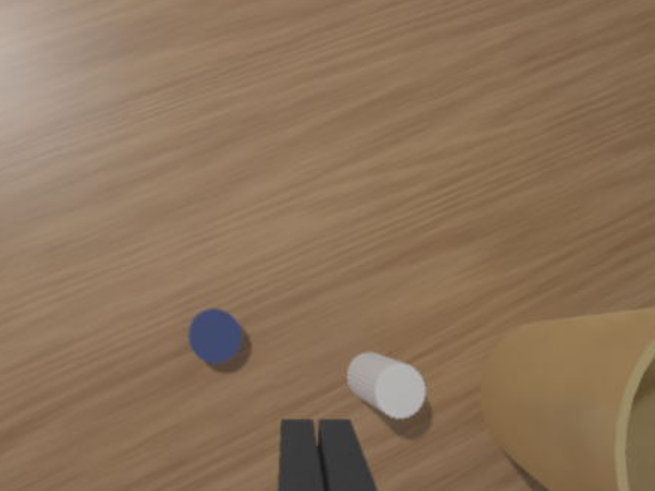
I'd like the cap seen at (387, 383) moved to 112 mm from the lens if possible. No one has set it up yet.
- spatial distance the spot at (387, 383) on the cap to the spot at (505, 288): 81 mm
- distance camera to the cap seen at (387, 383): 207 mm
